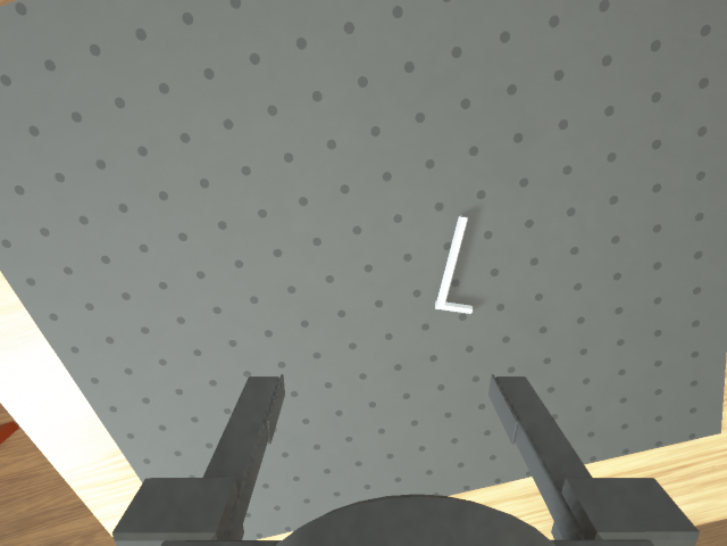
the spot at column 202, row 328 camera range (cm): 25.8
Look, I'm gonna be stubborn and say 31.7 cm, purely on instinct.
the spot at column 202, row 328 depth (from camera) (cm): 25.8
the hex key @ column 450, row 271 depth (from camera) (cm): 24.2
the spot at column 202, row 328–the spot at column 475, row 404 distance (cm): 21
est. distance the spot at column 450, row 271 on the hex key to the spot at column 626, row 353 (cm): 15.3
